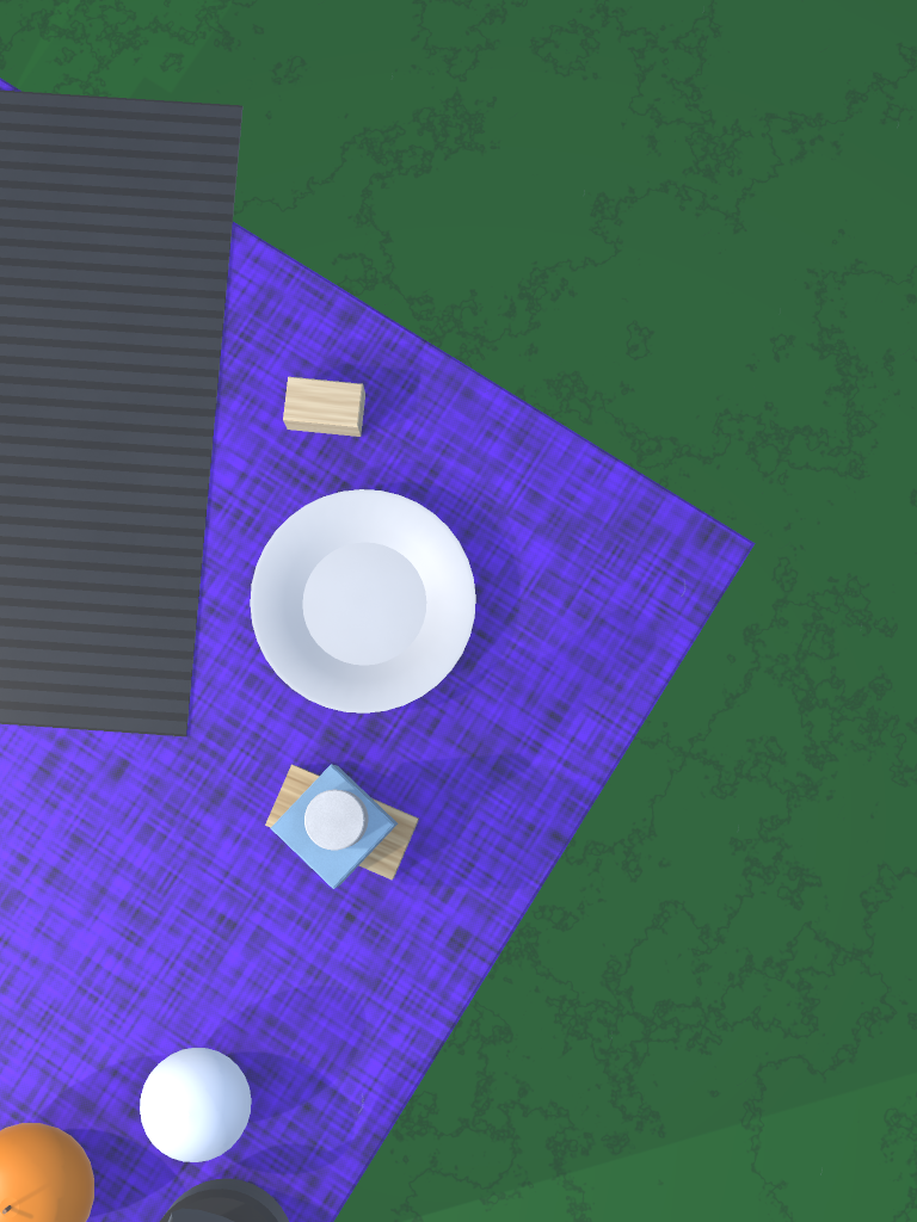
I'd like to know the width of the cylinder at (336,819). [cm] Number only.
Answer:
3.5
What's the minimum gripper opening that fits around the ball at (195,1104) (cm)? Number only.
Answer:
6.5
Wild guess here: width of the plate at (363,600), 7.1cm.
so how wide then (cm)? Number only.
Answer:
14.3
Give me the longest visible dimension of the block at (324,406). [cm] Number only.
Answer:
5
